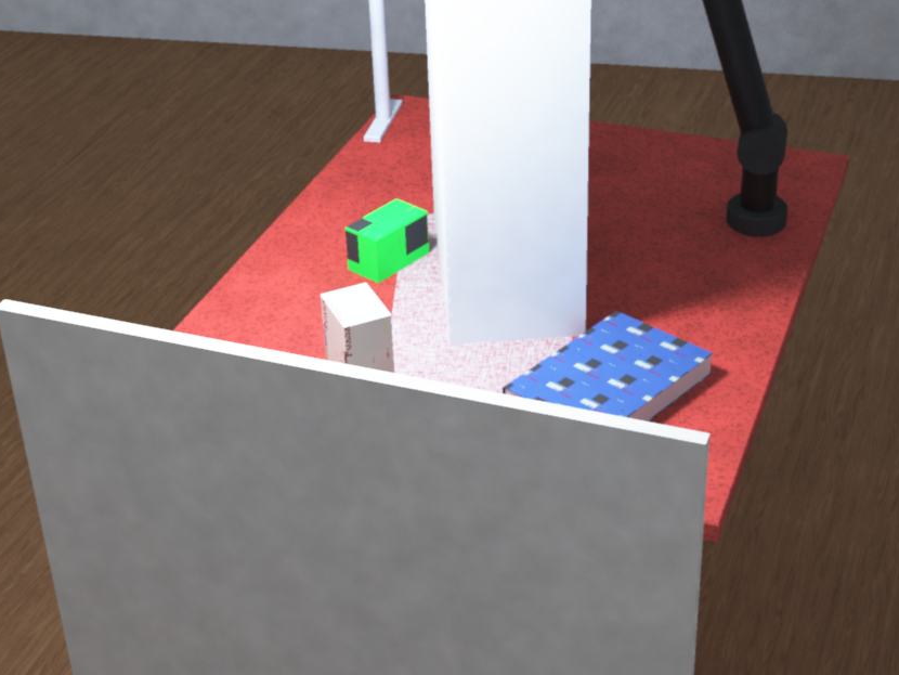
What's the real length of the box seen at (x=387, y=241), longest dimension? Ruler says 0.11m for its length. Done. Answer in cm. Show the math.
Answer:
Actual span ≈ 11.0 cm, as given
There's nothing to calculate: the length is 11.0 cm.
